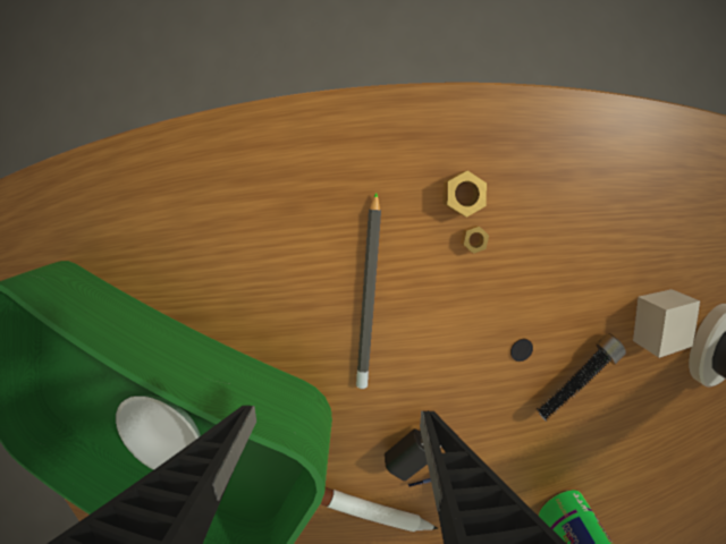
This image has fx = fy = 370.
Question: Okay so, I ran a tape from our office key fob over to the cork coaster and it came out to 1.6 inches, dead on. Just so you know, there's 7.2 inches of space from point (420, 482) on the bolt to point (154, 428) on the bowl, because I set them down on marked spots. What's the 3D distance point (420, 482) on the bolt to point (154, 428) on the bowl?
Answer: Straight line: 7.2 inches.

